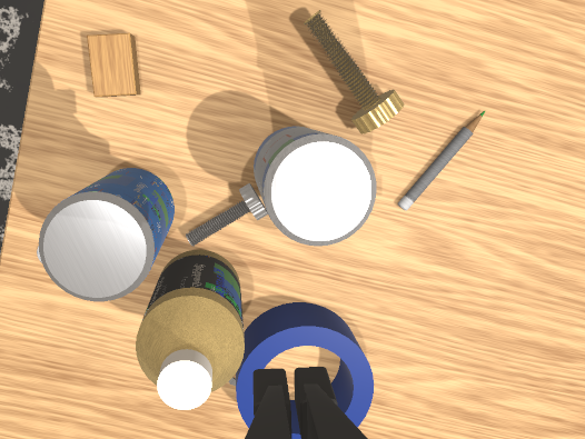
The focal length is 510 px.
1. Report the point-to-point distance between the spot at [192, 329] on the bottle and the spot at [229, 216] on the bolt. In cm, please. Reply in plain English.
Straight-line distance, the spot at [192, 329] on the bottle to the spot at [229, 216] on the bolt: 11.6 cm.
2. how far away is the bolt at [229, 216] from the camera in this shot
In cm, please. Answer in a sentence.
The depth at the bolt at [229, 216] is 39.3 cm.
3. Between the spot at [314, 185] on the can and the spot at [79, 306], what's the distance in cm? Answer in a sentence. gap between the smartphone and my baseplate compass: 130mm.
The 3D distance between the spot at [314, 185] on the can and the spot at [79, 306] comes to 24.4 cm.
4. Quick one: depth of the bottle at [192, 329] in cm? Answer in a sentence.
The bottle at [192, 329] sits 29.9 cm from the camera.
